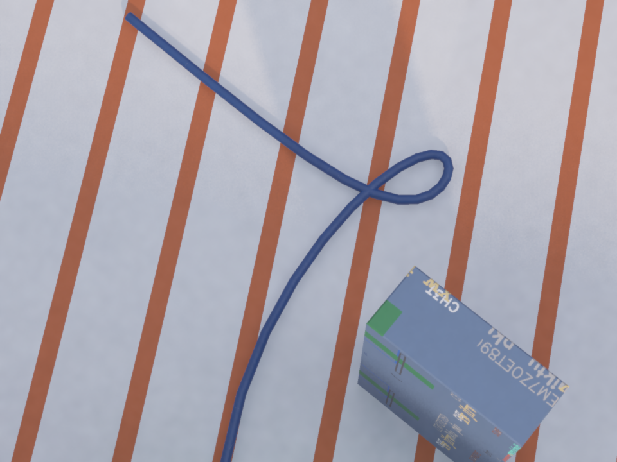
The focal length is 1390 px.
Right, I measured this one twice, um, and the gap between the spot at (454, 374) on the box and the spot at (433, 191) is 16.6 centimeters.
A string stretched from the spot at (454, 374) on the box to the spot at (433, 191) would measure 16.6 centimeters.
